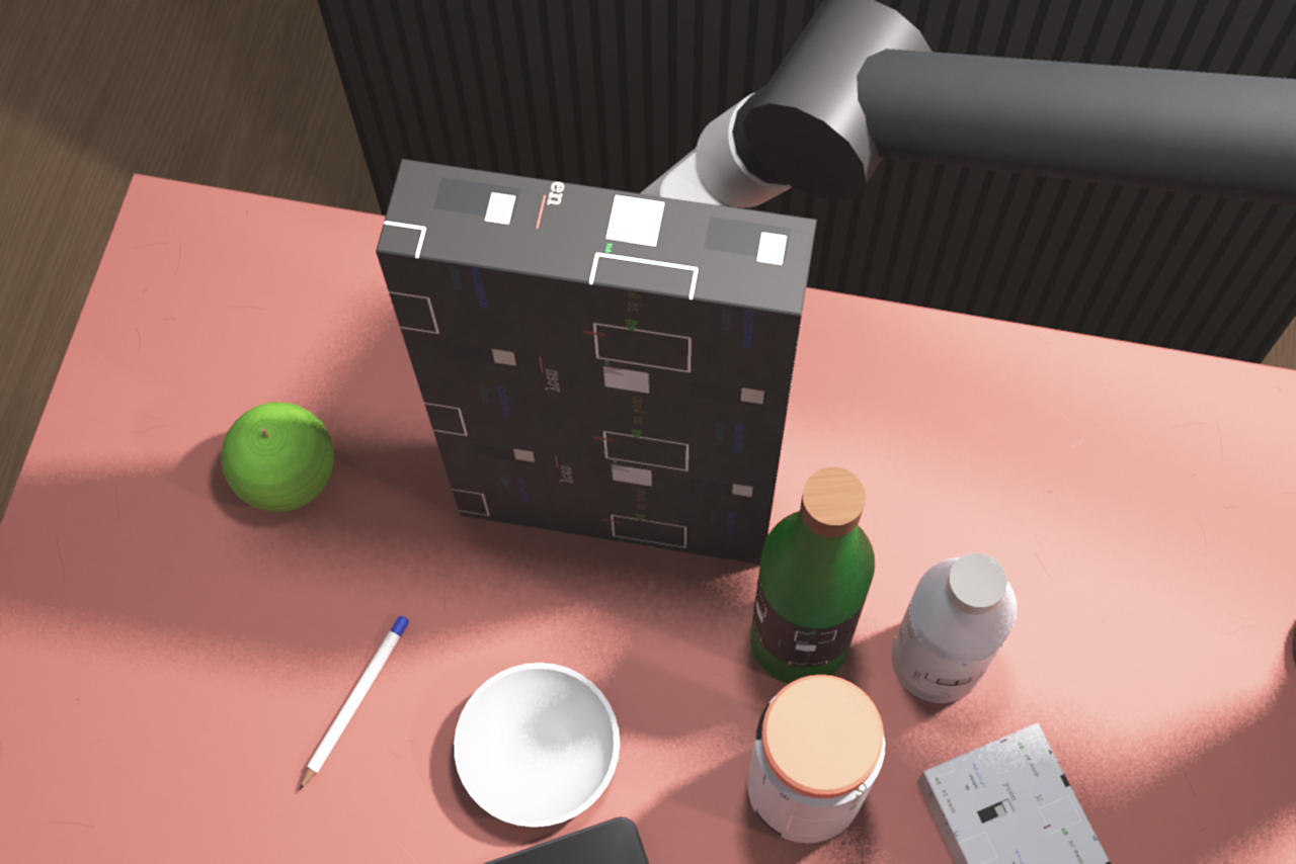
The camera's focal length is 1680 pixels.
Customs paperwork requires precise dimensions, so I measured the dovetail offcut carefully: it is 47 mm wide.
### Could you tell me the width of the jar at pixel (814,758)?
Approx. 66 mm

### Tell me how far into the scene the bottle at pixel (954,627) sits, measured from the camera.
Approx. 892 mm

